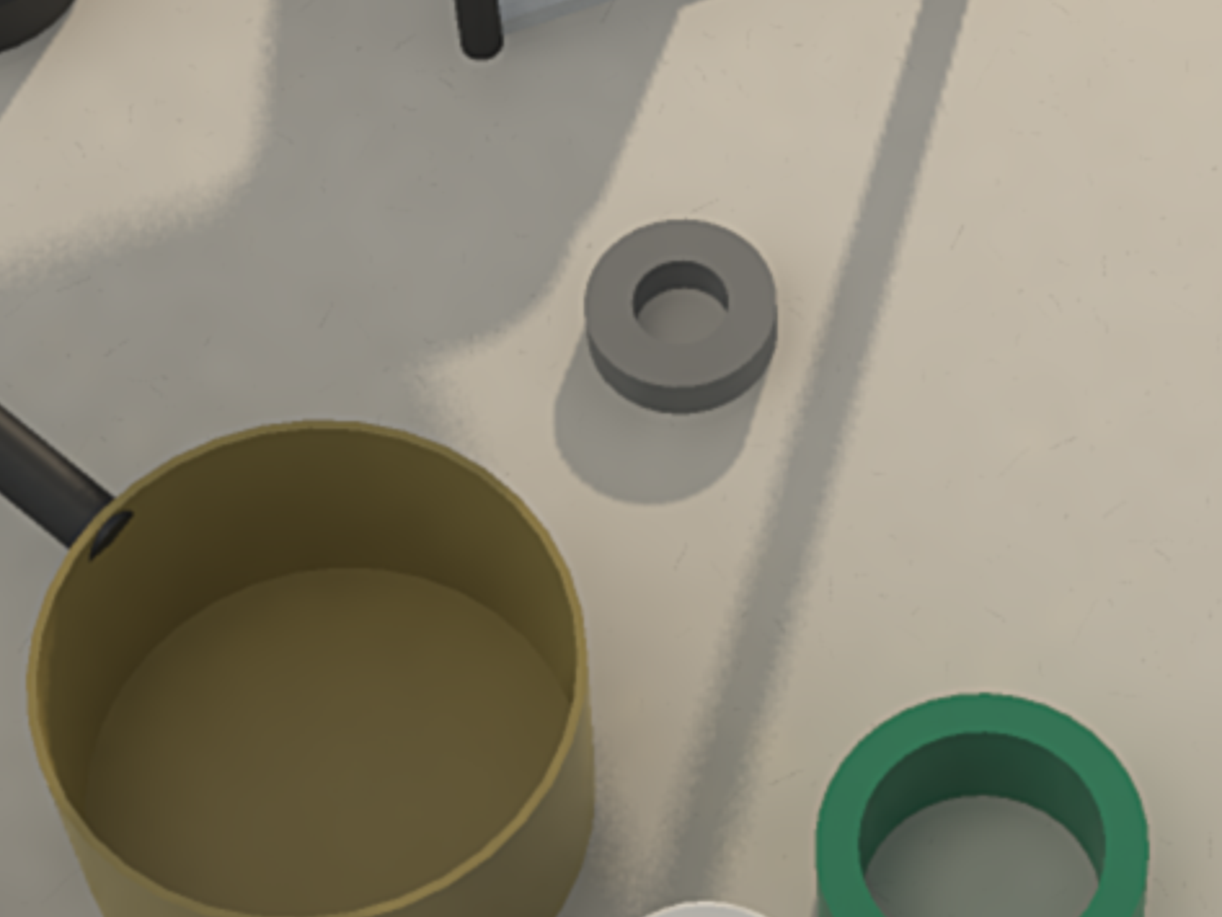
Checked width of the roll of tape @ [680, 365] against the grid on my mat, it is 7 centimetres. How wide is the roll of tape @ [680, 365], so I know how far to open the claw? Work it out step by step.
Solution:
Actual size ≈ 7.0 cm (from the question)
Answer: 7.0 cm
